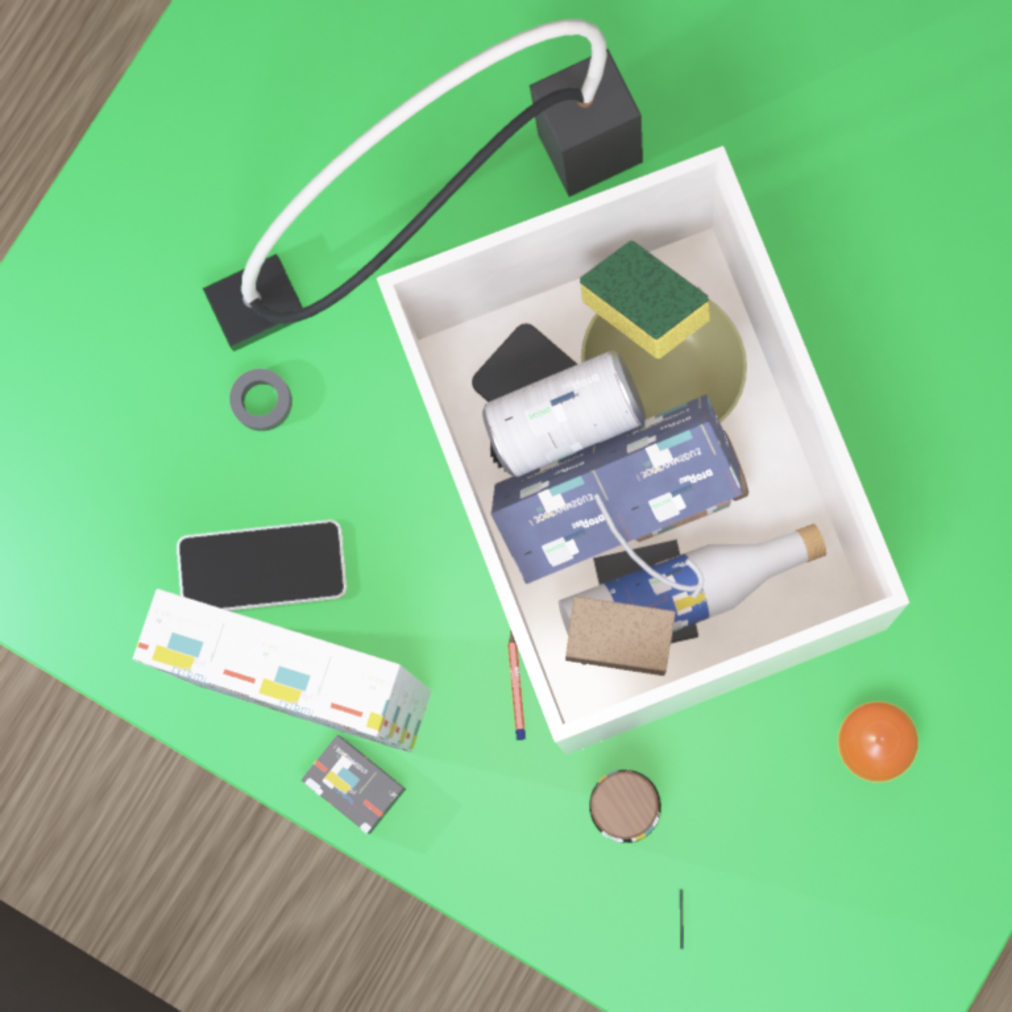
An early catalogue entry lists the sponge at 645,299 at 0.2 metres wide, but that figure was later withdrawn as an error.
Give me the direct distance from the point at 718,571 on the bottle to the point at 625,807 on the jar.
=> 0.22 metres
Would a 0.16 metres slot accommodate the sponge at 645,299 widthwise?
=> yep
